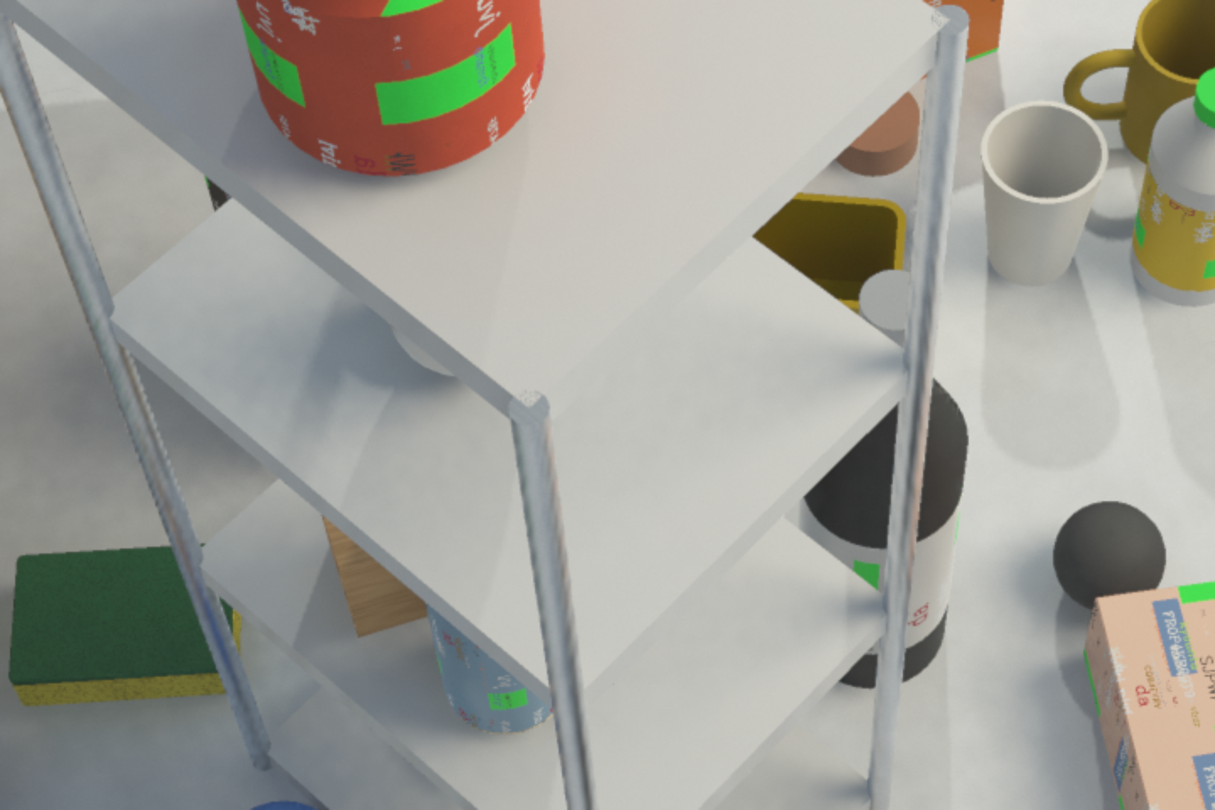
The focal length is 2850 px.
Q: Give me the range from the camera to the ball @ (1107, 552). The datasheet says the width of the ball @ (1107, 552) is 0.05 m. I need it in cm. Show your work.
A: Real size ≈ 5.0 cm (from the question)
Endpoints: (1056, 569), (1159, 533)
Size in pixels = √((1159 - 1056)² + (569 - 533)²) = 109 px
Depth = focal length × real size / size in pixels = 2850 × 5.0 / 109 = 130.7 cm
